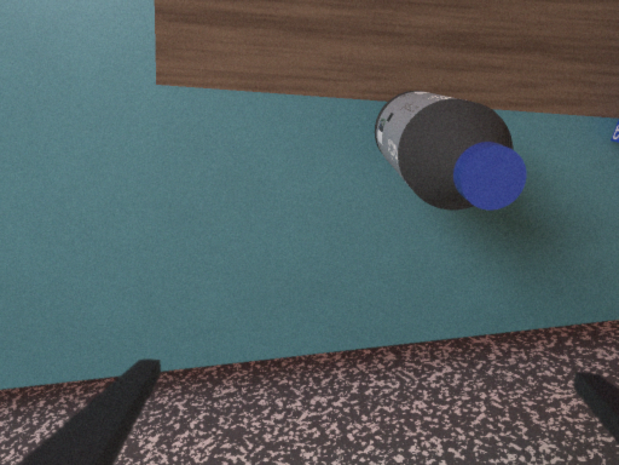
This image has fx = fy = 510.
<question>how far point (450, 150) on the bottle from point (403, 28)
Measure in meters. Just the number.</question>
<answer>0.181</answer>
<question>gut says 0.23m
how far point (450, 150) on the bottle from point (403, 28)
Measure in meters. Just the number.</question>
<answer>0.181</answer>
